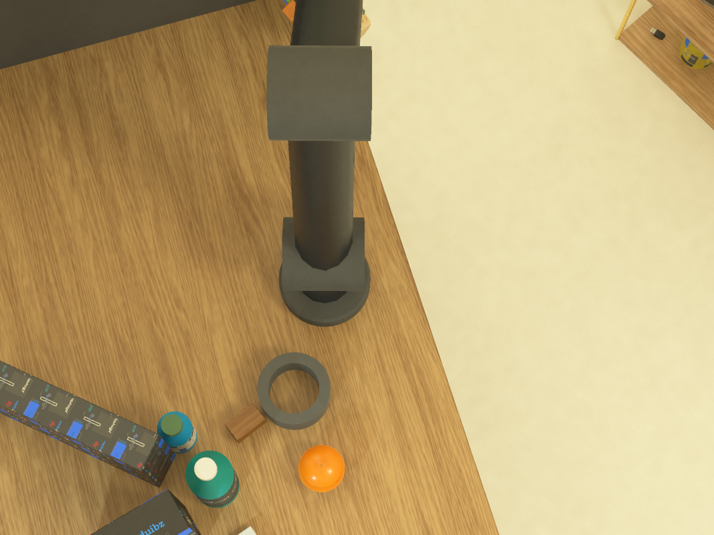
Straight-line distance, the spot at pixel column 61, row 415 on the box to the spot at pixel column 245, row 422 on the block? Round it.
0.3 meters
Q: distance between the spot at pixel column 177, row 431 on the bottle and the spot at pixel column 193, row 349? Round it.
0.2 meters
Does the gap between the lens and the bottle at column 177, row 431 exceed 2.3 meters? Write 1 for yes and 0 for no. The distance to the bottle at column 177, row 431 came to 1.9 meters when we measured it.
0
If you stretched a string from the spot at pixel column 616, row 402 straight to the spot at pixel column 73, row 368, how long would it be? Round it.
1.3 meters
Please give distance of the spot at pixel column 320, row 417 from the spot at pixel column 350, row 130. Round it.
0.6 meters
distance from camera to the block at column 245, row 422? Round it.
2 meters
